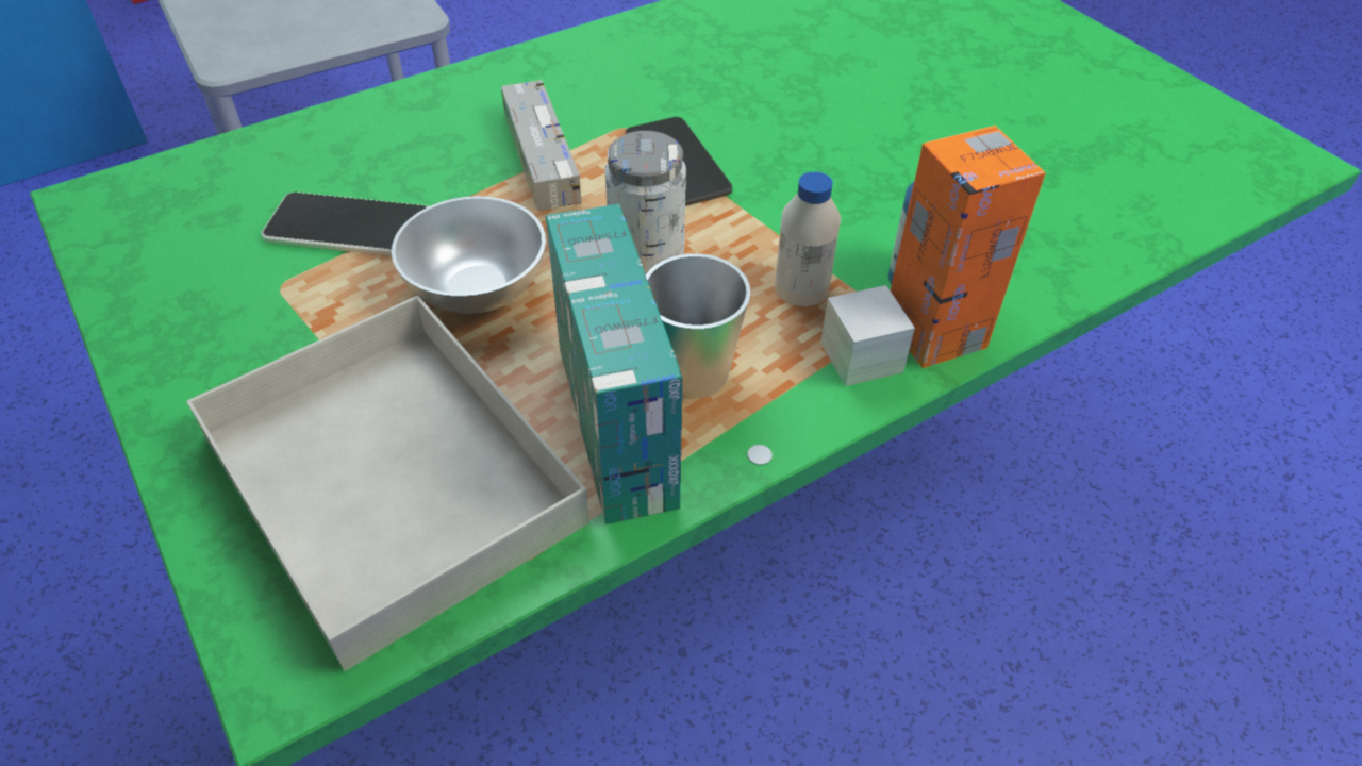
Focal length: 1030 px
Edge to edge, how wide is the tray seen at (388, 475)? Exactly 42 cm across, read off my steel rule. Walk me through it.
True span: about 42.0 cm (your figure)
Answer: 42.0 cm
